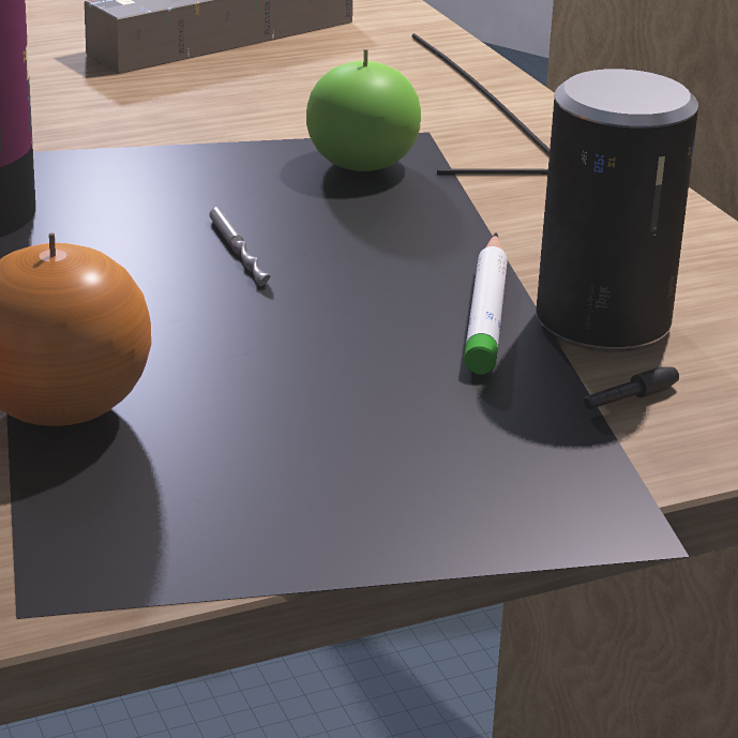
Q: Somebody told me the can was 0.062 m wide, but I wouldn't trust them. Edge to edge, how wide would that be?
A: 0.064 m
